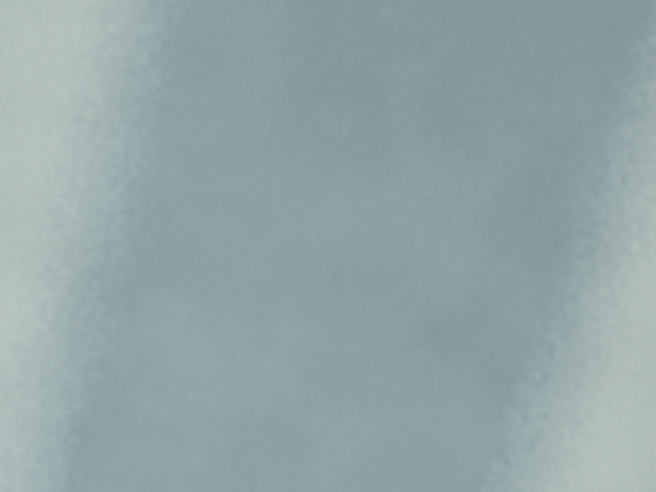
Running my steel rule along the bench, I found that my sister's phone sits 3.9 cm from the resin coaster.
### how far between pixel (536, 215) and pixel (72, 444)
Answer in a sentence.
My estimate is 8.8 cm.

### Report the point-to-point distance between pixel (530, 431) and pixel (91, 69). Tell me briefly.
Straight line: 9.2 cm.

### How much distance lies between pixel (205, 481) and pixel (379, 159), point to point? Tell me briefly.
roughly 6.4 cm

